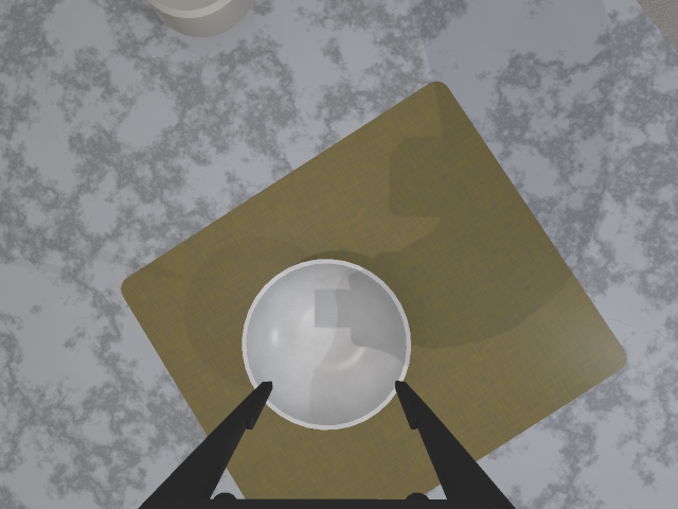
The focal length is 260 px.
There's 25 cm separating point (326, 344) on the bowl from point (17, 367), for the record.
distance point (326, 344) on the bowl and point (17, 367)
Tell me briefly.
From point (326, 344) on the bowl to point (17, 367) it is 25 cm.

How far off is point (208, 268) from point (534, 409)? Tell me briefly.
In the real scene, point (534, 409) and point (208, 268) are separated by 27.6 cm, point to point.

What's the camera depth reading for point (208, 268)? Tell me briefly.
The depth of point (208, 268) is 20.9 cm.

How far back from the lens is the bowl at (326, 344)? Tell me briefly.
The depth of the bowl at (326, 344) is 20.1 cm.

